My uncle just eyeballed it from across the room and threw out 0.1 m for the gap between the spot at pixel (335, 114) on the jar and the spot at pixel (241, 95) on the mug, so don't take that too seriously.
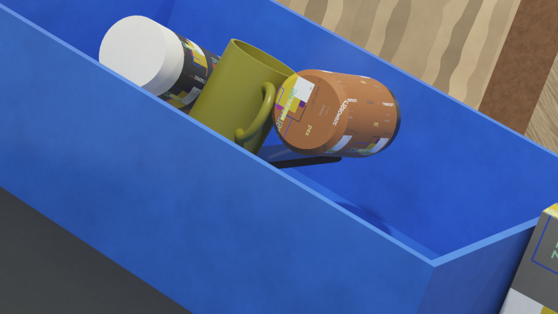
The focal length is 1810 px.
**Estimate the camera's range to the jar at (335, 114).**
1.75 m.

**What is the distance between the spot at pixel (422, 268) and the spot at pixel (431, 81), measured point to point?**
0.96 m.

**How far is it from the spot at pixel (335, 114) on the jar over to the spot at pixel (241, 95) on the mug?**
0.11 m.

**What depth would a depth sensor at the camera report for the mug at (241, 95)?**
1.81 m.

